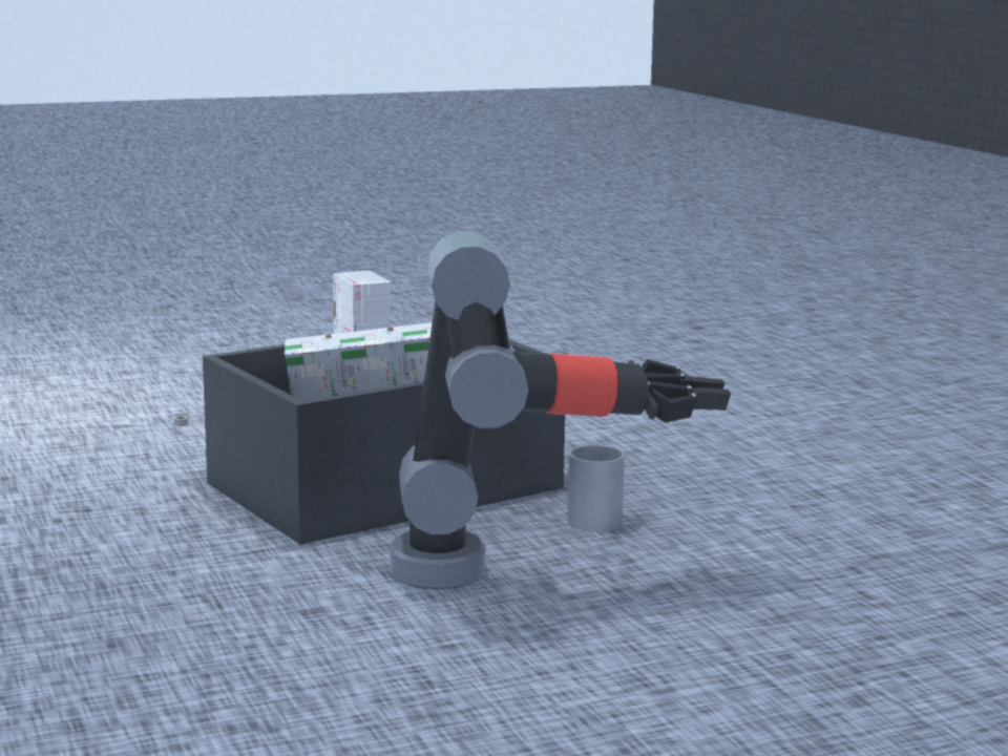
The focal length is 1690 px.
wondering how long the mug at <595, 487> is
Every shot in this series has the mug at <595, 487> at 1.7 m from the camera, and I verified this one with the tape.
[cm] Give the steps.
Depth ≈ 170.0 cm (as stated)
Opposite edges: (594, 530), (596, 445)
Size in the image = √((596 - 594)² + (530 - 445)²) = 85 px
Physical size = depth × size in the image / focal length = 170.0 × 85 / 1690 = 8.6 cm
